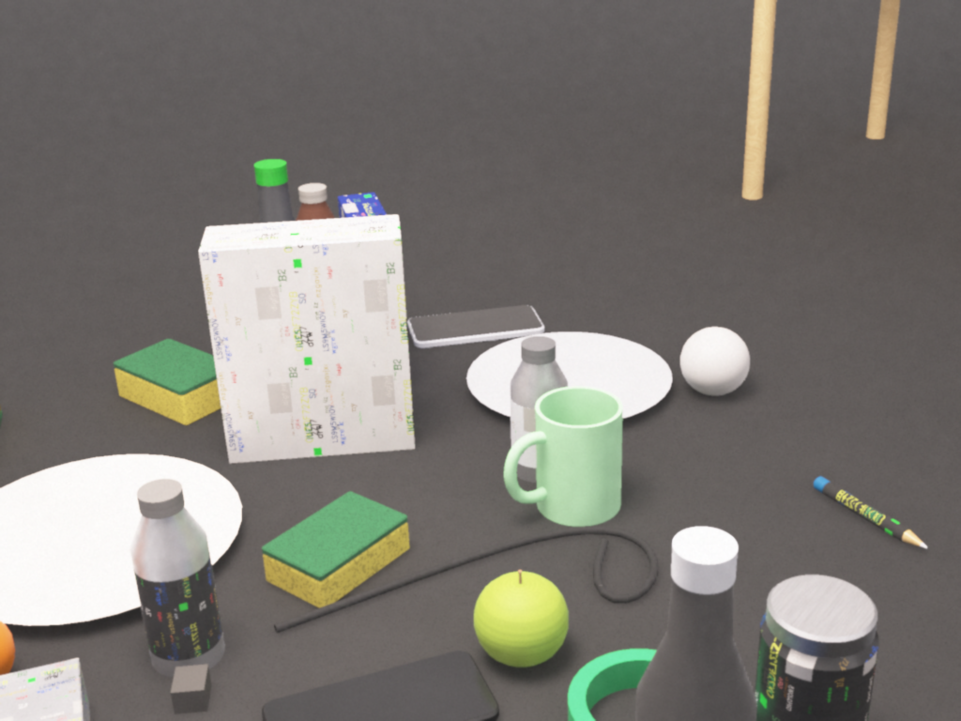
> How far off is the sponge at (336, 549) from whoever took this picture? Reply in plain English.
About 0.916 metres.
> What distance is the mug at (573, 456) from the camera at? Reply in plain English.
About 0.962 metres from the camera.
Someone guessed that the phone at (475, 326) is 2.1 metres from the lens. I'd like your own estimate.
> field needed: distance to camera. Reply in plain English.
Around 1.333 metres.
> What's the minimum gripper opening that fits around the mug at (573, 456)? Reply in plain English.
It's about 0.093 metres across.
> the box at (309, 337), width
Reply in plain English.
0.168 metres, roughly.
